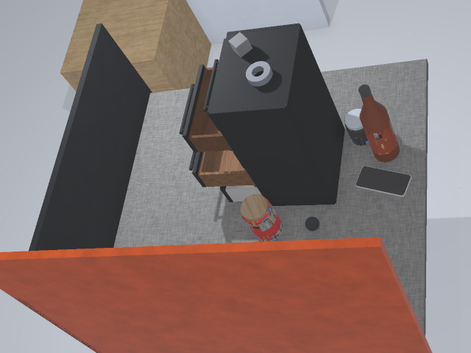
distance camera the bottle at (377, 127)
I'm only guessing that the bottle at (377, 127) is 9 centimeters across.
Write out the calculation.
True span ~ 7.5 cm
Endpoints: (362, 127), (389, 118)
Span in pixels = sqrt((389 - 362)**2 + (127 - 118)**2) = 28 px
Focal length ~ 760 px
Distance from the camera = focal length * true span / span in pixels = 760 * 7.5 / 28 = 203.6 cm
